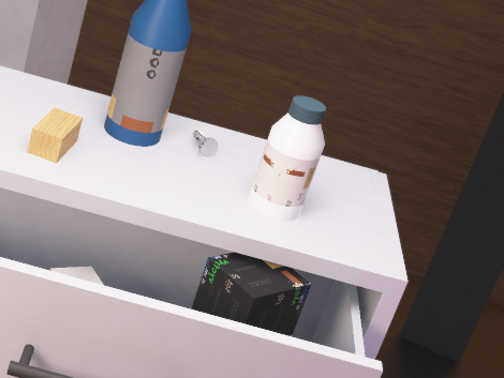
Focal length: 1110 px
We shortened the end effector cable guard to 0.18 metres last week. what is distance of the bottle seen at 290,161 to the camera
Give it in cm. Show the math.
Real size ≈ 4.9 cm
Edges: (264, 149), (317, 166)
Size in the image = √((317 - 264)² + (166 - 149)²) = 56 px
Depth = focal length · real size / size in the image = 1110 · 4.9 / 56 = 97.1 cm
